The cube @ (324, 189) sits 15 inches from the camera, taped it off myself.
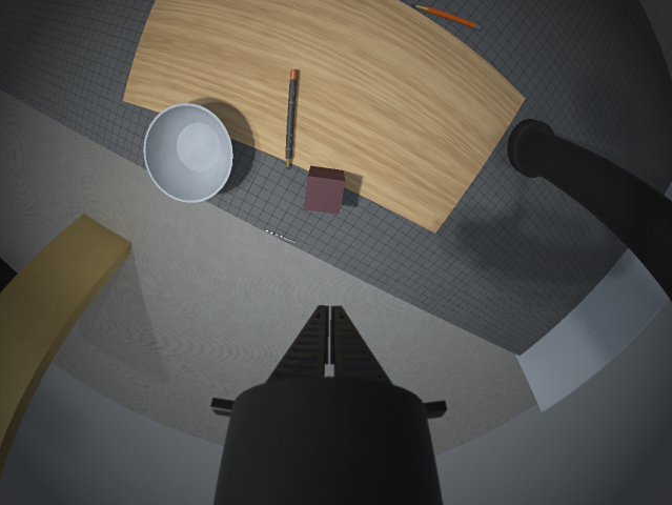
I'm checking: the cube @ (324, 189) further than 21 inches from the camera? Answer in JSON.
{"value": false}

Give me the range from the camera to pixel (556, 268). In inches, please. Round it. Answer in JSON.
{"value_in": 22}

